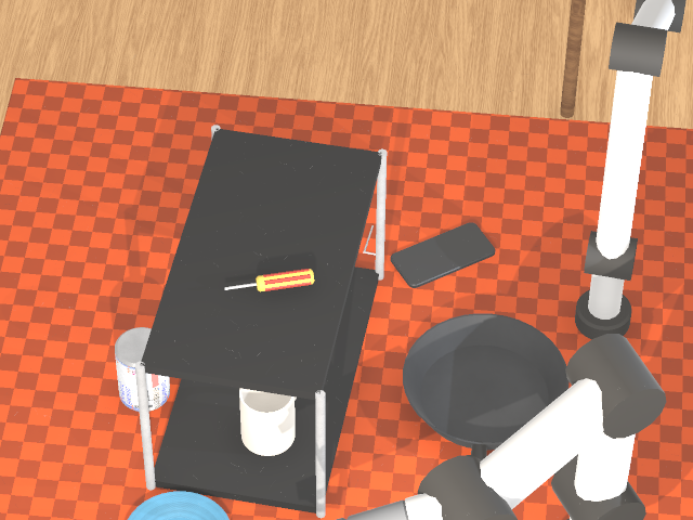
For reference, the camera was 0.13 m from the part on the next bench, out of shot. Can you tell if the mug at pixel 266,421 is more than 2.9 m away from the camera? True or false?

true

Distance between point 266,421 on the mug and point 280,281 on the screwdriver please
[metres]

around 0.2 m

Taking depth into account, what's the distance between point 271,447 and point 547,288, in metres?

around 0.5 m

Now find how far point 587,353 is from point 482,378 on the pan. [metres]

around 0.5 m

